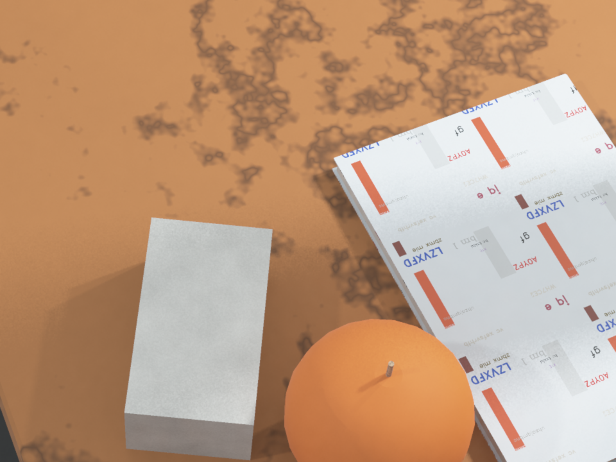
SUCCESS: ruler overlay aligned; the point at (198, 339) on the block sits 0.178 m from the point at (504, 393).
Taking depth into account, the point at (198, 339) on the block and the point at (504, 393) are 0.178 m apart.
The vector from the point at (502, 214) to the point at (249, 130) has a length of 0.167 m.
